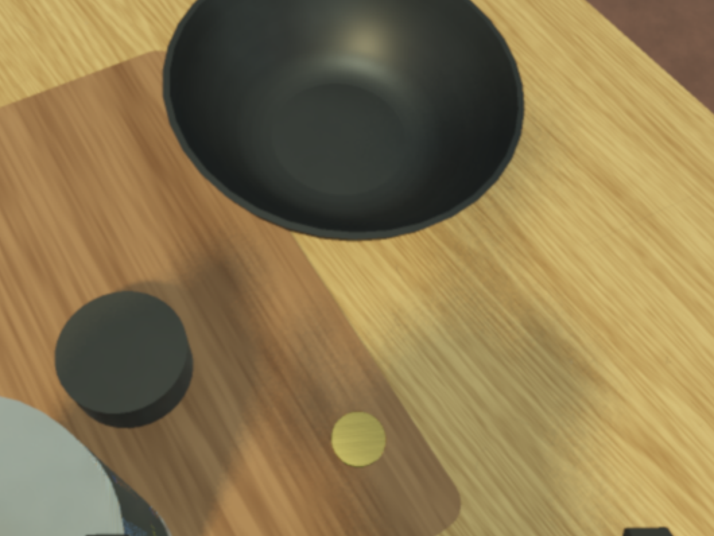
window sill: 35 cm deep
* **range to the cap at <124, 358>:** 27.5 cm
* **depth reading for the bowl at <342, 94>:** 36.6 cm
